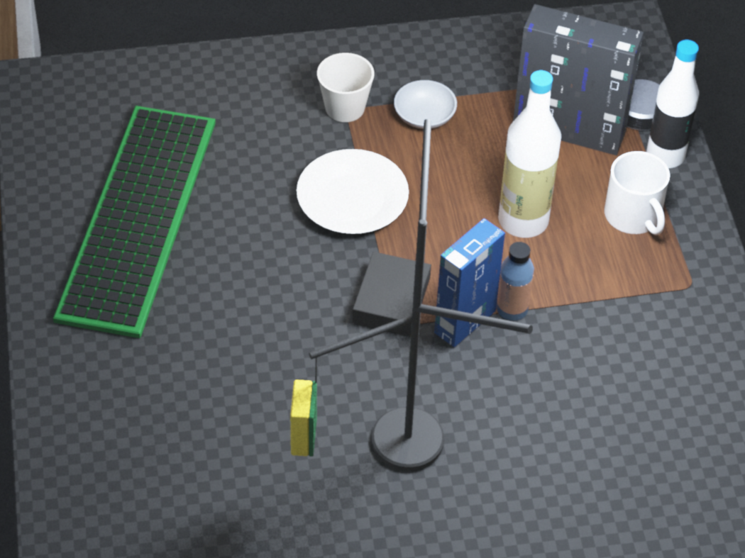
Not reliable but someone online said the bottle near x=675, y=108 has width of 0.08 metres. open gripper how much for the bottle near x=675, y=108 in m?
0.06 metres
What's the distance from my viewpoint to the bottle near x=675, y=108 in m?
2.99 metres
